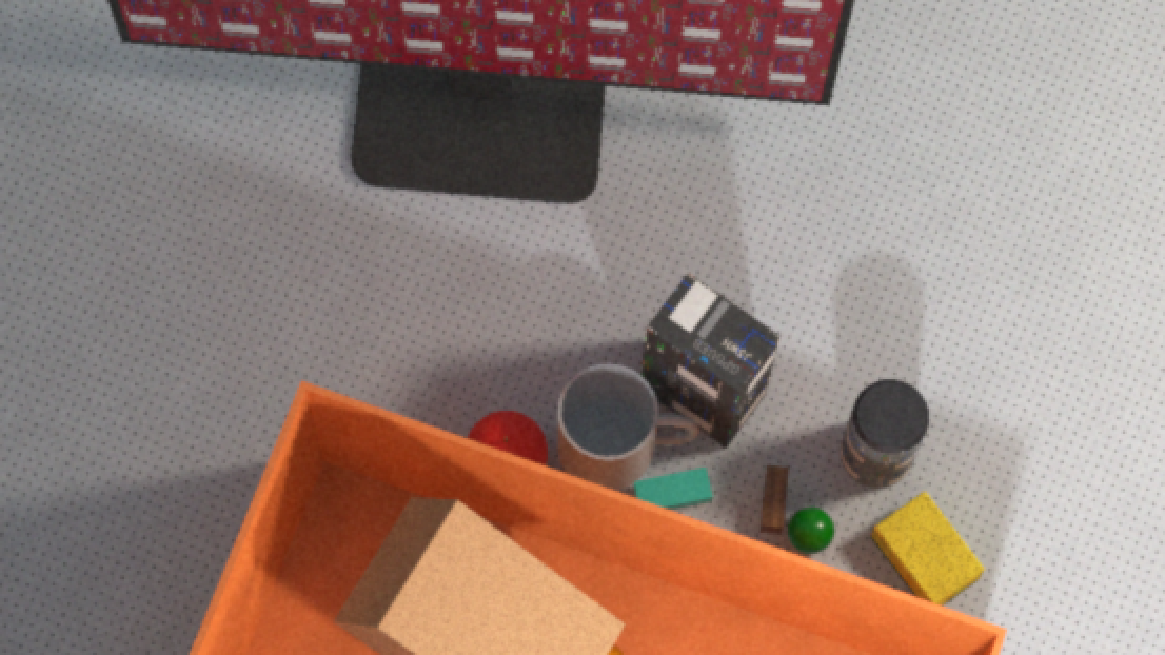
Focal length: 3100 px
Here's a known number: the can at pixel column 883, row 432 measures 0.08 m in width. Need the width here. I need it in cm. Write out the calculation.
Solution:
Actual size ≈ 8.0 cm (from the question)
So the width is 8.0 cm.
